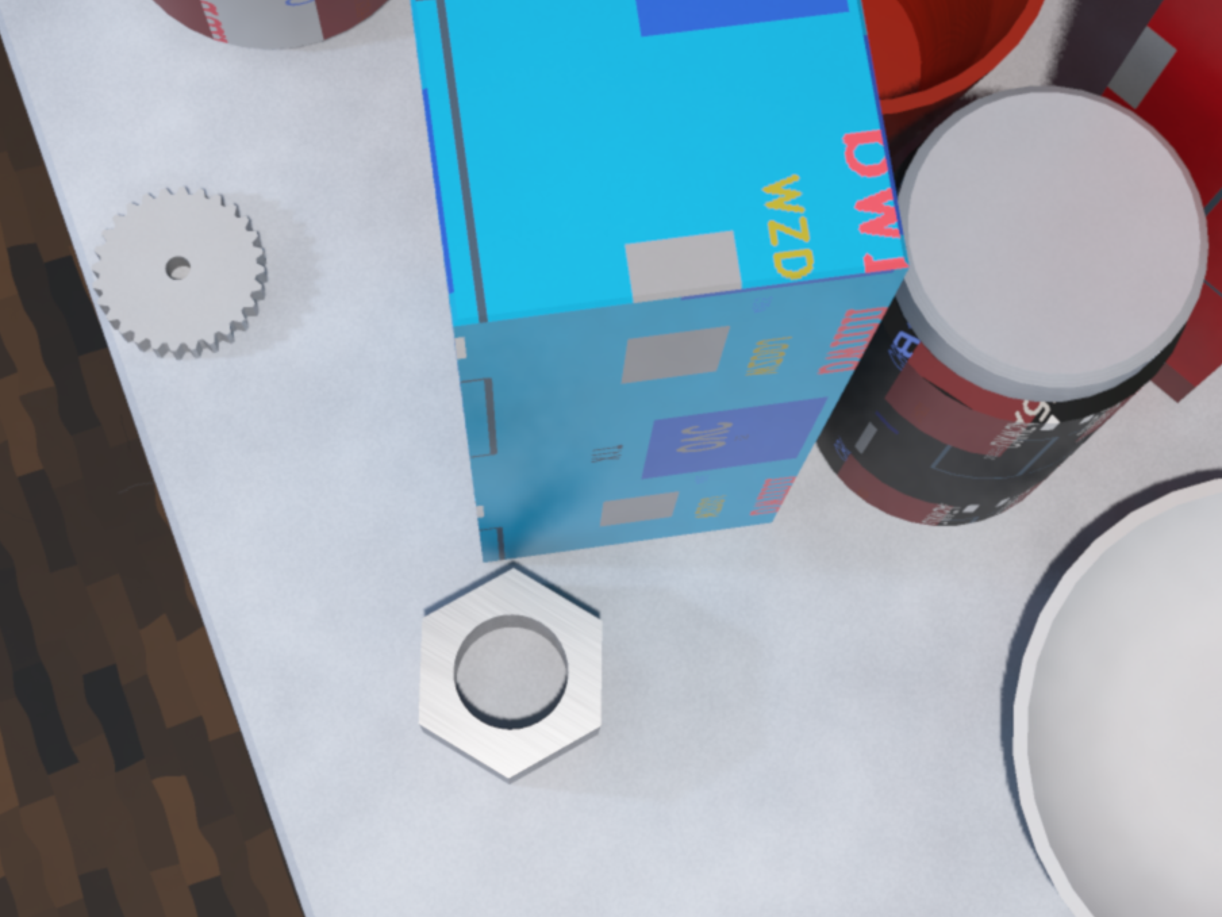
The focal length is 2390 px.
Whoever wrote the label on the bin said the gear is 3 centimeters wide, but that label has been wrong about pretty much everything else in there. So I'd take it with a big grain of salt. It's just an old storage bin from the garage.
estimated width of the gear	4 centimeters
